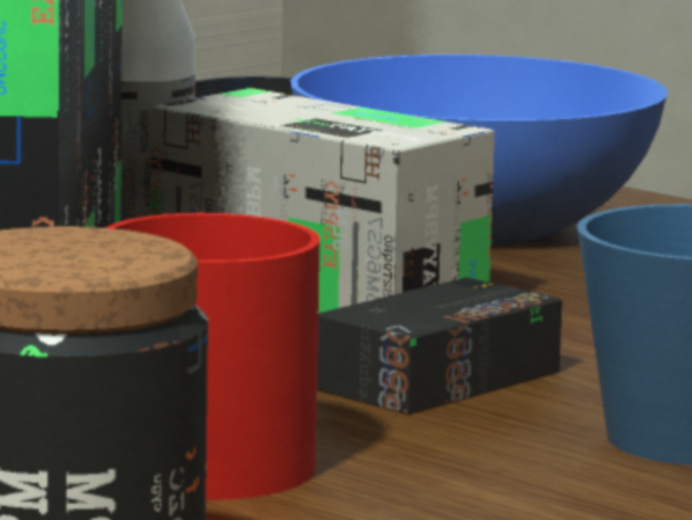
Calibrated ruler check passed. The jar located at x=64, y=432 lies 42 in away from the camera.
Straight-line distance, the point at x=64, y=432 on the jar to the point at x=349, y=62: 29.8 in.
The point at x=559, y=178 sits 65.3 in from the camera.
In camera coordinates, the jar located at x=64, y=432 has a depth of 42 in.
